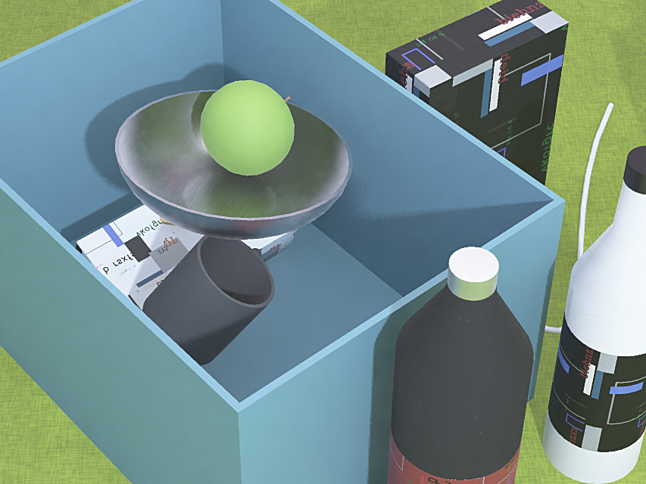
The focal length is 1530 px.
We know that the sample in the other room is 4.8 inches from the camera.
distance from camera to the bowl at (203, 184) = 48.6 inches
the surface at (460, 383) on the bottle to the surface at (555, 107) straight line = 17.6 inches
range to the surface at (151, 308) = 46.6 inches
